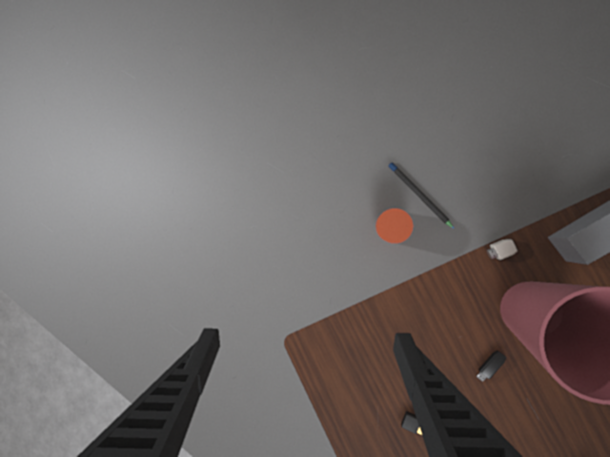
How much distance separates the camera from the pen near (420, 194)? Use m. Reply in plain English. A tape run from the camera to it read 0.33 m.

The depth is 0.33 m.

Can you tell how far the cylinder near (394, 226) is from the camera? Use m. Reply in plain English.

Depth: 0.308 m.

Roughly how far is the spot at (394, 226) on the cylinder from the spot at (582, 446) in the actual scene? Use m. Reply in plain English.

0.284 m

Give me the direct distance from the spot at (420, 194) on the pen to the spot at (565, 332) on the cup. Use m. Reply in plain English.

Straight line: 0.187 m.

